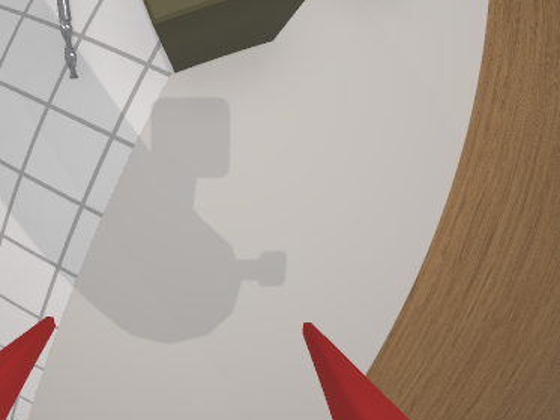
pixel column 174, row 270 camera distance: 20 cm
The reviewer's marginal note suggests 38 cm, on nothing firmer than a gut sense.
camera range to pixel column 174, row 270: 20 cm
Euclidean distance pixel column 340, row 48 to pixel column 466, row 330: 144.4 cm
